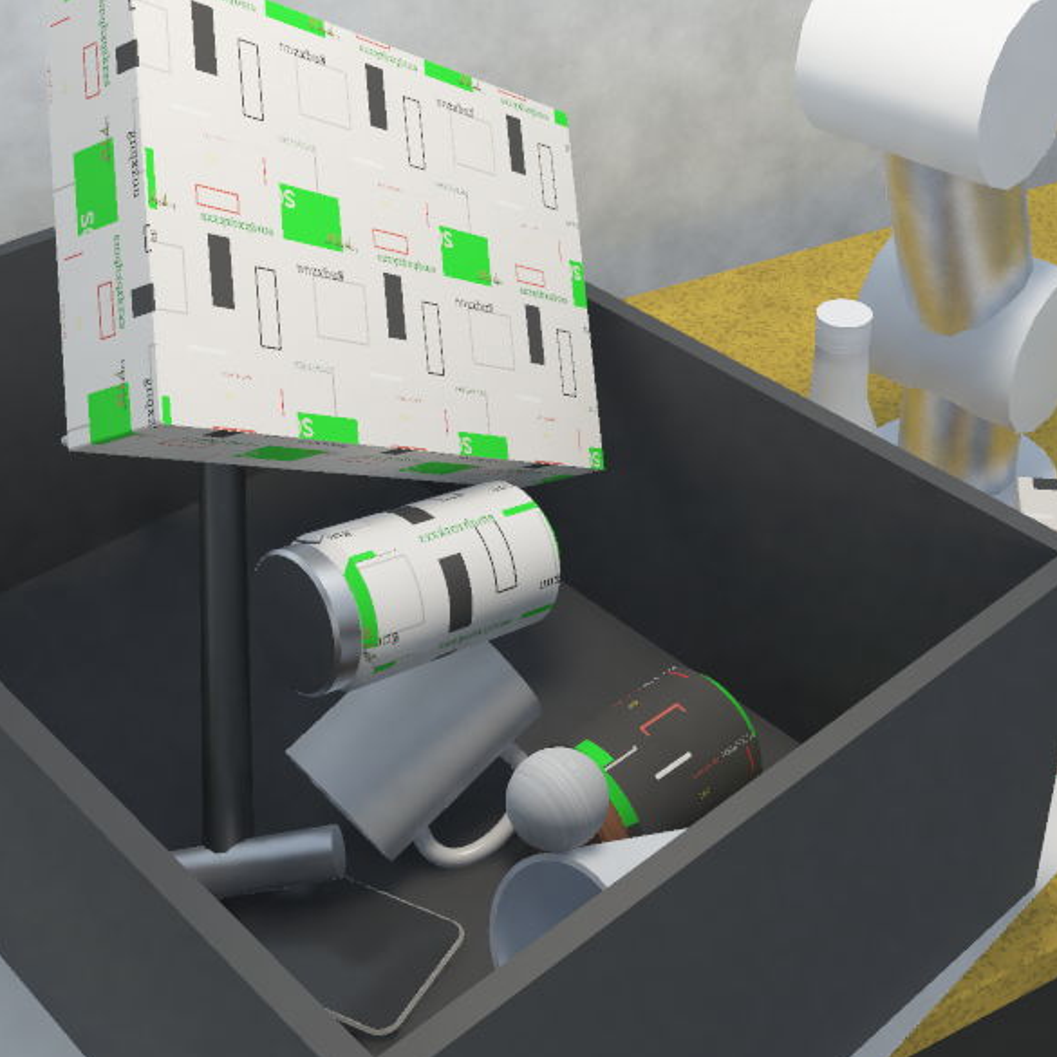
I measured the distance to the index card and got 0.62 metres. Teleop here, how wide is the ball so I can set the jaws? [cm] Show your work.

Depth ≈ 70.2 cm
Endpoints: (506, 799), (608, 799)
Size in pixels = 608 - 506 = 102 px
Focal length ≈ 1720 px
Real size = depth × size in pixels / focal length = 70.2 × 102 / 1720 = 4.2 cm
